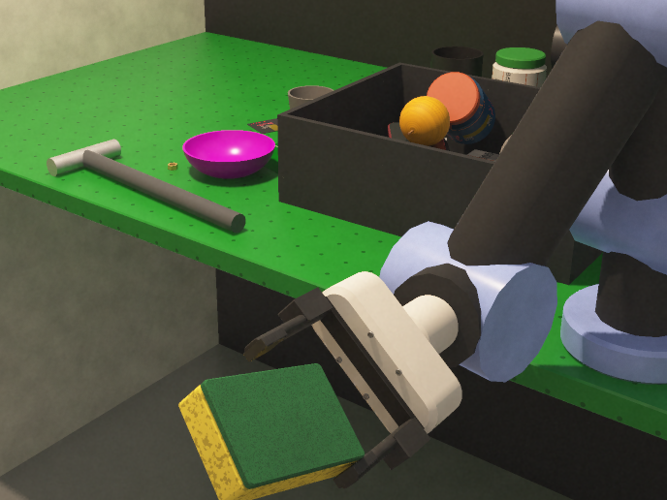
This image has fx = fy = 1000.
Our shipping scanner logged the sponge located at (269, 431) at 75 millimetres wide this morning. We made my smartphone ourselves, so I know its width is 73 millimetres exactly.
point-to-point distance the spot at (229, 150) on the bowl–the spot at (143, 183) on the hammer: 174 millimetres
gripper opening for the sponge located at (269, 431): 75 millimetres
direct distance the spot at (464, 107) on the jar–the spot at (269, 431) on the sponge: 774 millimetres
